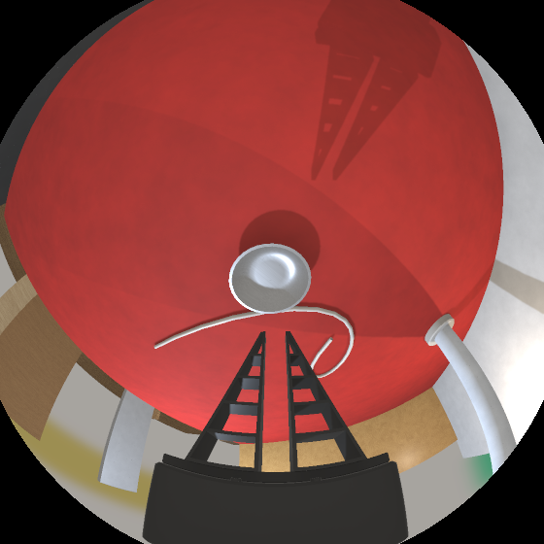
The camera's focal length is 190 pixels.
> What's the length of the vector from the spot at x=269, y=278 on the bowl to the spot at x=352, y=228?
11 centimetres
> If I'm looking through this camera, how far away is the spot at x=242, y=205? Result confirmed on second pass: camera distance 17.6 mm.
It looks closer to 17.6 centimetres, so I'd double-check that 17.6 mm.
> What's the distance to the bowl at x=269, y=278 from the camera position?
21.3 centimetres
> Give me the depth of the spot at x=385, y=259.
21.4 centimetres
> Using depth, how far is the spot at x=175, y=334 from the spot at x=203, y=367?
9.7 centimetres
